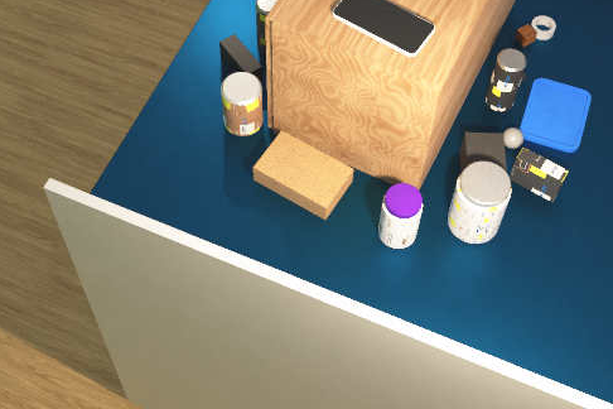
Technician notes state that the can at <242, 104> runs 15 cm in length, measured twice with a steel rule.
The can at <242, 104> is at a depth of 218 cm.
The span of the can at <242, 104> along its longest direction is 15 cm.
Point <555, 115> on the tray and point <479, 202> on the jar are 44 cm apart.
